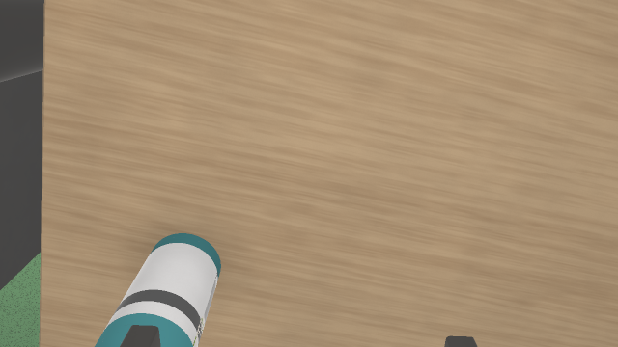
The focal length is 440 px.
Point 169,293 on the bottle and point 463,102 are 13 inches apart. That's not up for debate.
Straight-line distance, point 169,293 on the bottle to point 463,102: 13 inches.
